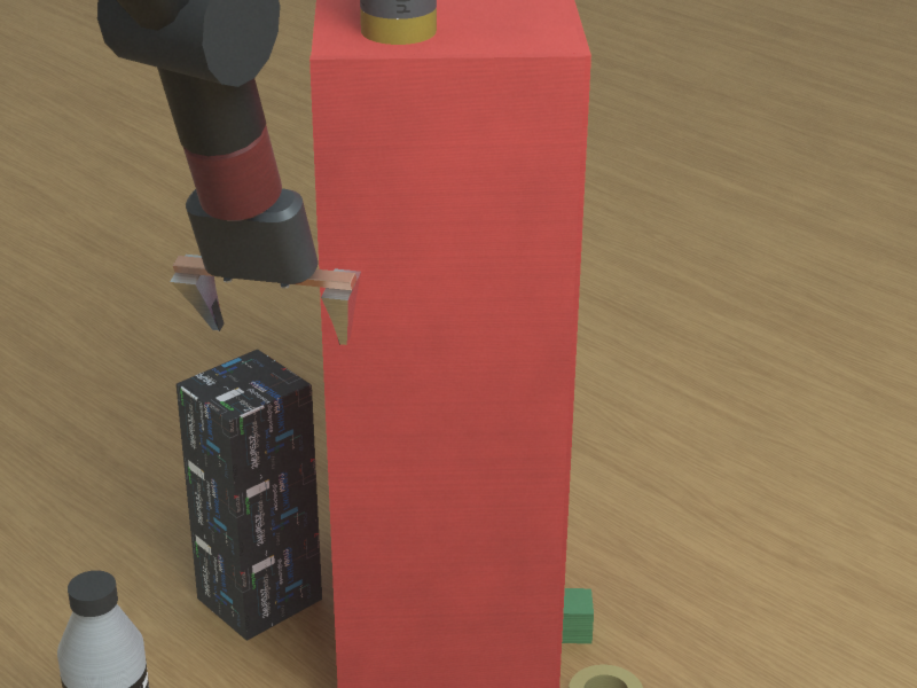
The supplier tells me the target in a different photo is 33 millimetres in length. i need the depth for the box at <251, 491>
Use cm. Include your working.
Physical span ≈ 21.3 cm
Opposite edges: (240, 356), (268, 629)
Span in pixels = √((268 − 240)² + (629 − 356)²) = 274 px
Focal length ≈ 1640 px
Distance from the camera = focal length × physical span ÷ span in pixels = 1640 × 21.3 ÷ 274 = 127.5 cm
